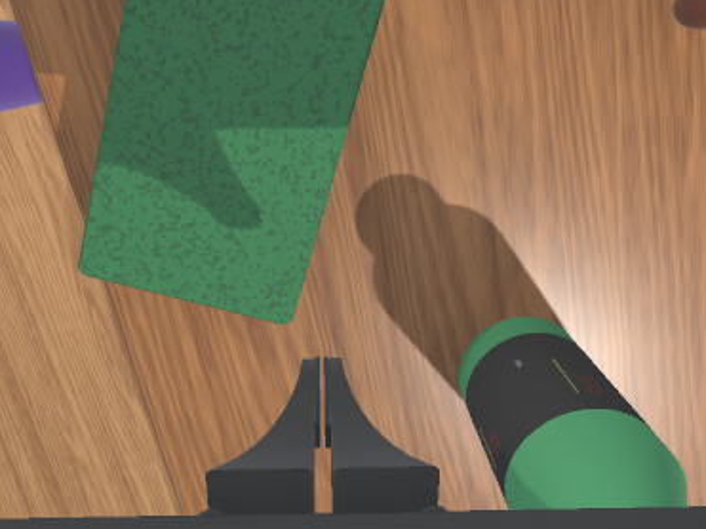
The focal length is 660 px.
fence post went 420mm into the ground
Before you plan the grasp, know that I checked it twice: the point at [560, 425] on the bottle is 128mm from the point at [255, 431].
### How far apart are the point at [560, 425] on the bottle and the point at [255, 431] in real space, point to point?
128mm

